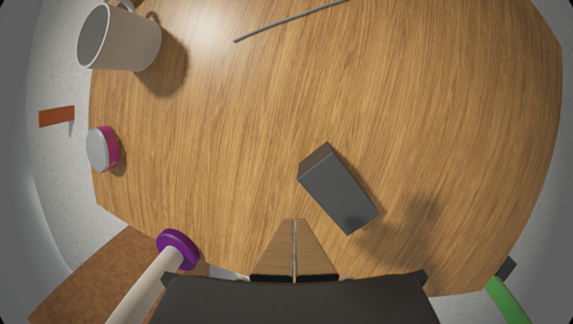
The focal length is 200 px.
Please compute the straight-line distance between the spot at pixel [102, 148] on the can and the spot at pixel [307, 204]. The distance is about 34.8 cm.
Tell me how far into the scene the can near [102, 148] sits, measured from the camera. It's about 24.1 cm away.
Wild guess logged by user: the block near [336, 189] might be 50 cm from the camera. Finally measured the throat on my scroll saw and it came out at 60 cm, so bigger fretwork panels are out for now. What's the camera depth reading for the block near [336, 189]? Maybe 19.4 cm.
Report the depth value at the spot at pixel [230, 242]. 30 cm.
